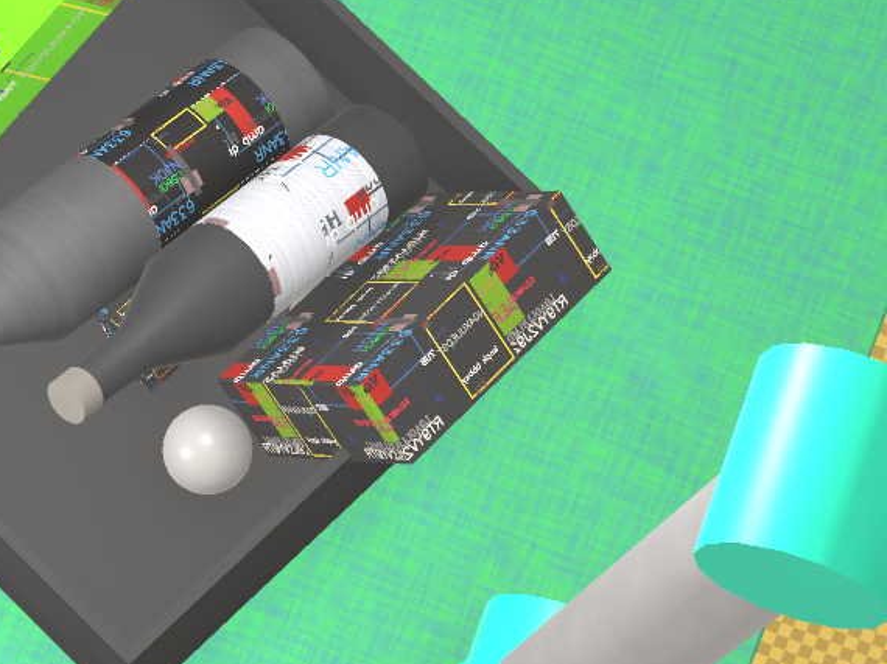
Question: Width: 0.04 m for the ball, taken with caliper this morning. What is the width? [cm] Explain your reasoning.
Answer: Actual size = 4.0 cm (as stated)
Answer: 4.0 cm
